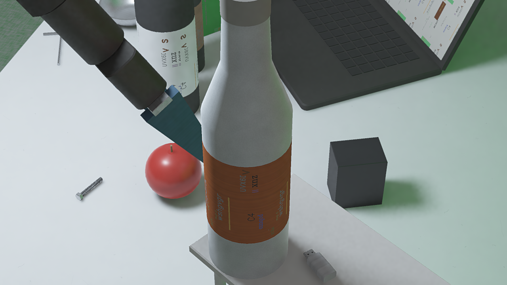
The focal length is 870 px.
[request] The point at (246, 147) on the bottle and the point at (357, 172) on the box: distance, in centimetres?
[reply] 51 cm
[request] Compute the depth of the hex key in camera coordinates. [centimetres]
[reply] 132 cm
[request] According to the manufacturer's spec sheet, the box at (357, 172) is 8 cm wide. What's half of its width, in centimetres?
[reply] 4 cm
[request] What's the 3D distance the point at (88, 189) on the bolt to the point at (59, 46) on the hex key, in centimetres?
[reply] 33 cm
